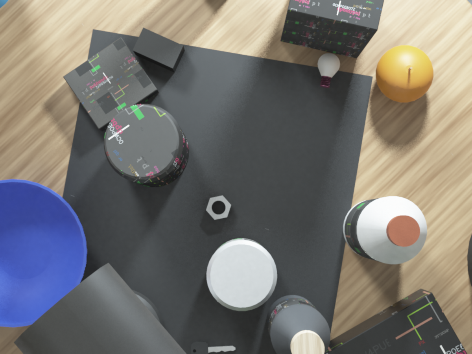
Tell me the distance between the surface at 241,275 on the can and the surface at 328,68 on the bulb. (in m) Between the surface at 241,275 on the can and the surface at 328,68 on the bulb, the distance is 0.267m.
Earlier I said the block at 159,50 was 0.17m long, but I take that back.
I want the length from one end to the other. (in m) The span of the block at 159,50 along its longest direction is 0.054m.
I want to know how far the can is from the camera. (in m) The distance from the camera to the can is 0.934m.
